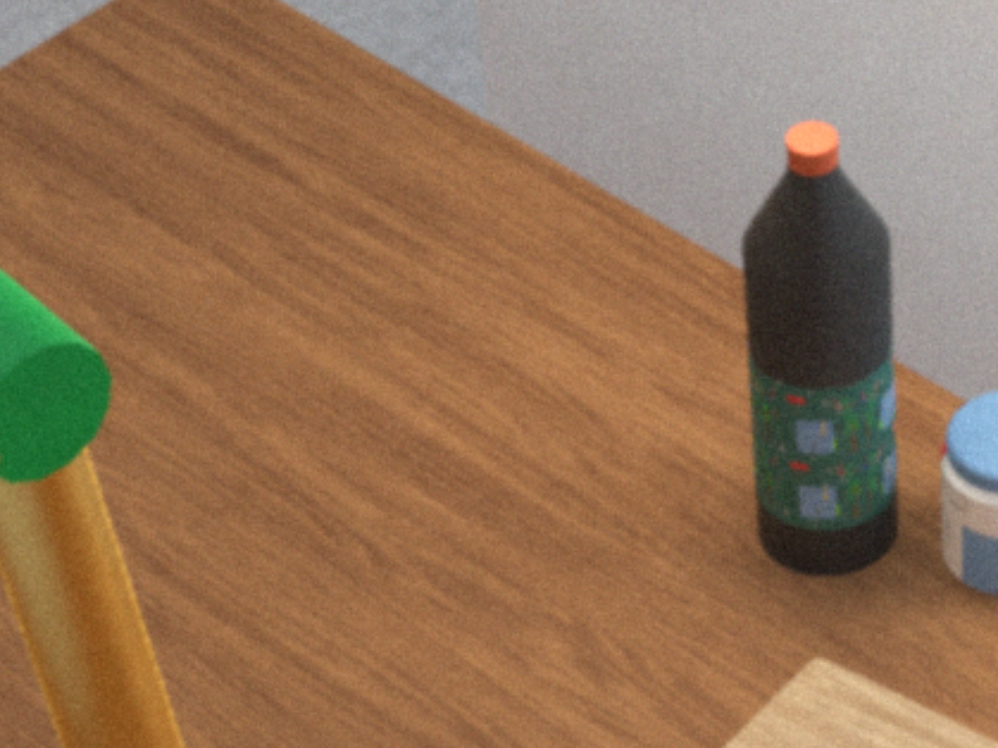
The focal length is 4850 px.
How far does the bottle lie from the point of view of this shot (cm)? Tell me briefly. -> 287 centimetres or so.
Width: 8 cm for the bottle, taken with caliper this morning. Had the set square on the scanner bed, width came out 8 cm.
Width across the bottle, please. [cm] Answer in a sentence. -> No need to estimate: it's 8 centimetres.
